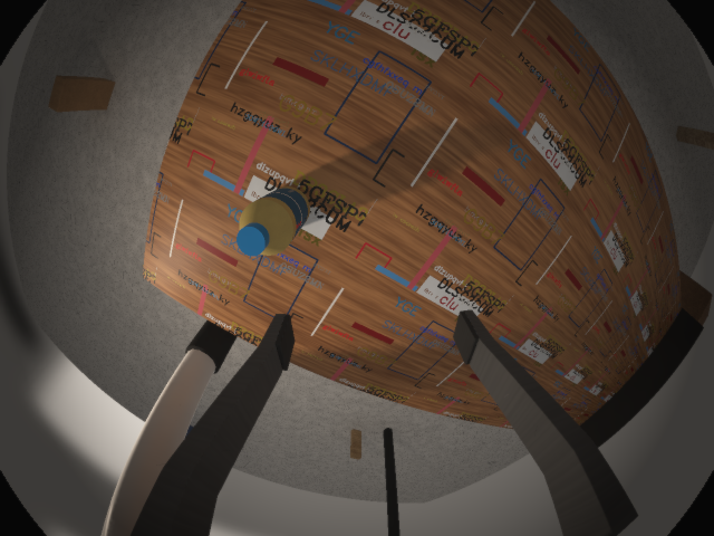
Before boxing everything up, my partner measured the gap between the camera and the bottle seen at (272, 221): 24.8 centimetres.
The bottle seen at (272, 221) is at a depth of 24.8 centimetres.
